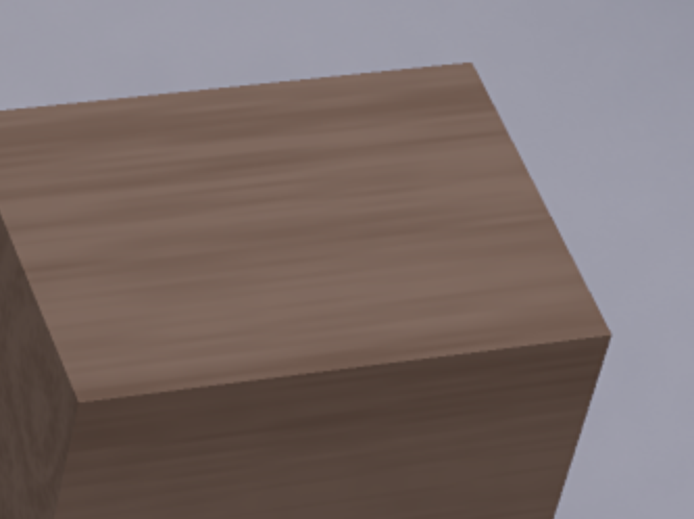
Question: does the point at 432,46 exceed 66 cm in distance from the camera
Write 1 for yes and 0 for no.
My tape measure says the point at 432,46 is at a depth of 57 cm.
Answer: 0

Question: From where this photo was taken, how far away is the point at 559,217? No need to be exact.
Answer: 55 cm

